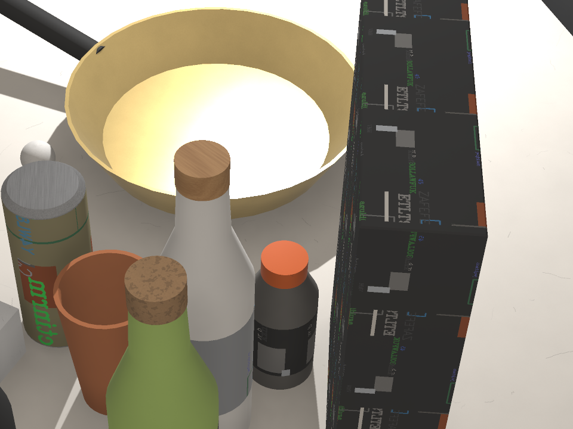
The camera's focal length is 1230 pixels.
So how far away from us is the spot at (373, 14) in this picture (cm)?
63.4 cm
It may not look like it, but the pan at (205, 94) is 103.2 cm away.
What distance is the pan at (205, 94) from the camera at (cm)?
103.2 cm
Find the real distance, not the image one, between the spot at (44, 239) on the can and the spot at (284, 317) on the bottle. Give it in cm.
15.7 cm
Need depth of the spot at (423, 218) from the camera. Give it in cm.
52.2 cm
